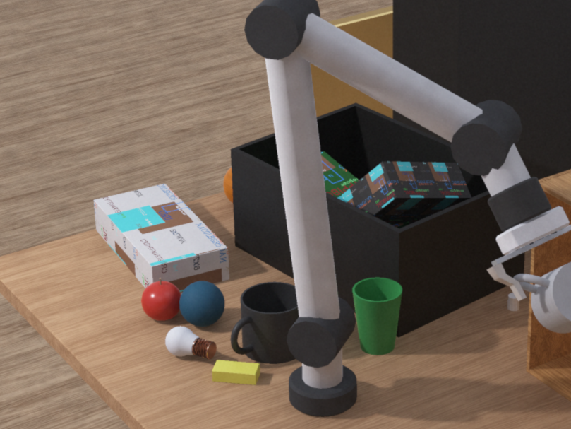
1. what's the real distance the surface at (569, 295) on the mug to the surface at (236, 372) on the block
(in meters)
0.52
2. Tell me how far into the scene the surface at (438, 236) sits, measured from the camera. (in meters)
2.5
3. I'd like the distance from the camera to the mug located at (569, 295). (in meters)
2.13
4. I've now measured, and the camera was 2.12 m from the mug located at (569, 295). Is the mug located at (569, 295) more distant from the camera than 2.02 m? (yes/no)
Yes.
